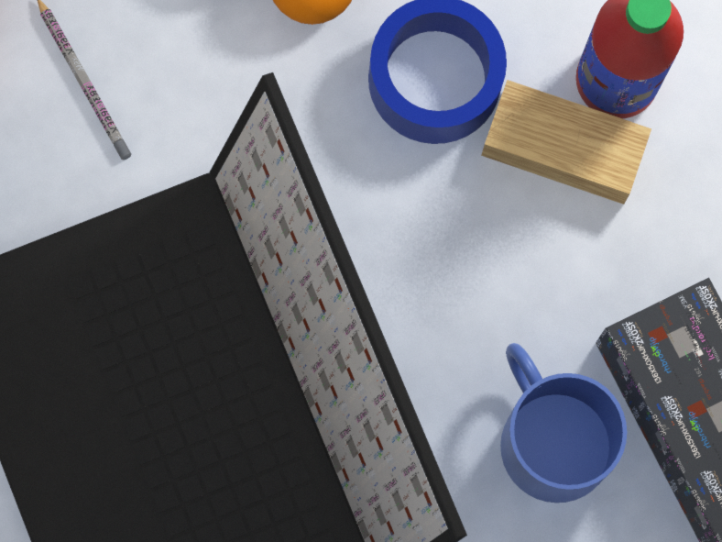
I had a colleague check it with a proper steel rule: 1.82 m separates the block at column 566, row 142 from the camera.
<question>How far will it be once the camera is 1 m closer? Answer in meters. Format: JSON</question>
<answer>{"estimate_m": 0.82}</answer>
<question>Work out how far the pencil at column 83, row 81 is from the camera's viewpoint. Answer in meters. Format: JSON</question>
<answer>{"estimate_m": 1.84}</answer>
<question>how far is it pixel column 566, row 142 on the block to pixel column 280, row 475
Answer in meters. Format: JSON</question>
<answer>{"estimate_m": 0.31}</answer>
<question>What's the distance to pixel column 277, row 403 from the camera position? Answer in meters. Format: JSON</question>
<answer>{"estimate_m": 1.8}</answer>
